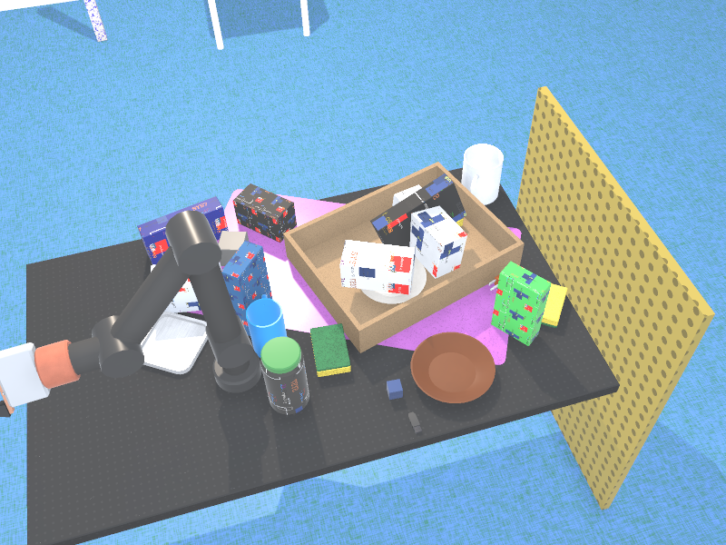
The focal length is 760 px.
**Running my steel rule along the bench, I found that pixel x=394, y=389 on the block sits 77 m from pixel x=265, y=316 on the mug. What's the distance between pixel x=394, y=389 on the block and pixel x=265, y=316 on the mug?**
I think there's been a mix-up: it looks like 0.29 m, not 77 m.

